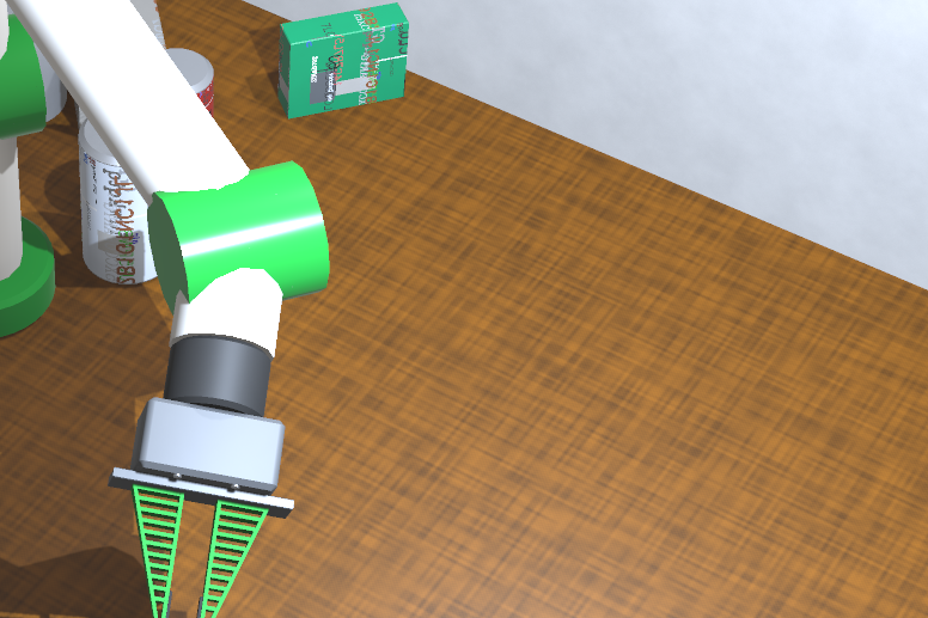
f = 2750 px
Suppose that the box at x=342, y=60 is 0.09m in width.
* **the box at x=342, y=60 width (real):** 0.09m.
